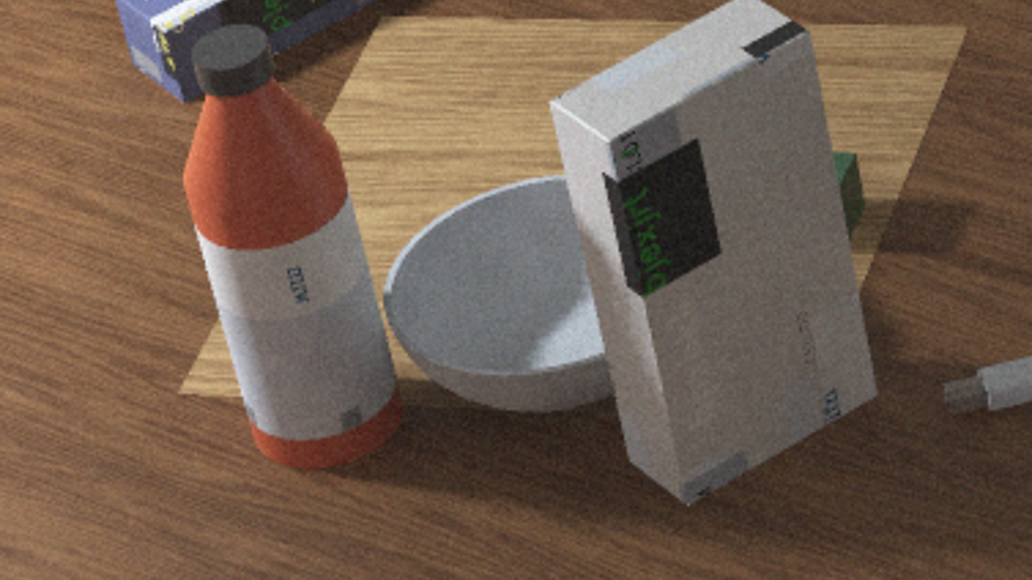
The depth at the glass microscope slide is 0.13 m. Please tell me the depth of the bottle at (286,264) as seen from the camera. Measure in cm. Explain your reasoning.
Actual span: about 6.1 cm
Opposite edges: (206, 266), (356, 225)
Apparent span = sqrt((356 - 206)^2 + (266 - 225)^2) = 156 px
Focal length: about 5370 px
Distance from the camera = focal length * actual span / apparent span = 5370 * 6.1 / 156 = 210.0 cm
